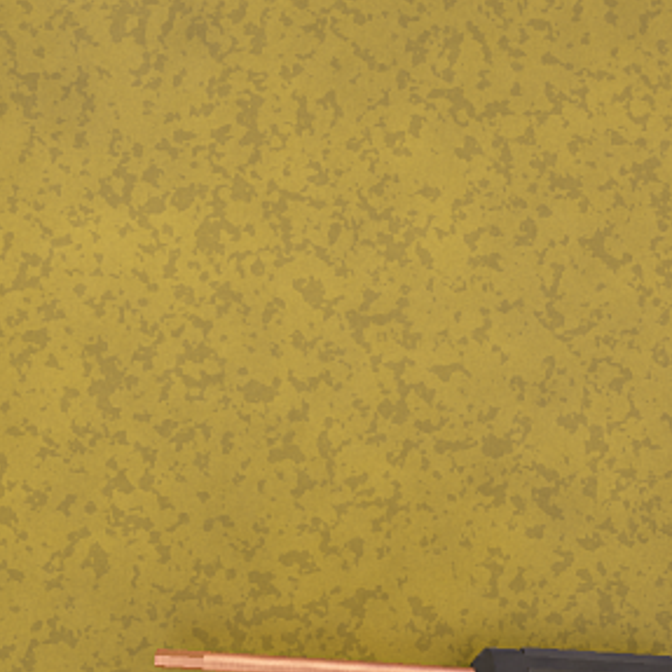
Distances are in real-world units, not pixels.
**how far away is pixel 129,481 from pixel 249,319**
4.4 cm

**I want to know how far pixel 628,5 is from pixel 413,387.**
10.2 cm

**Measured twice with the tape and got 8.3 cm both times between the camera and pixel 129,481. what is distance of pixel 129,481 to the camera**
8.3 cm

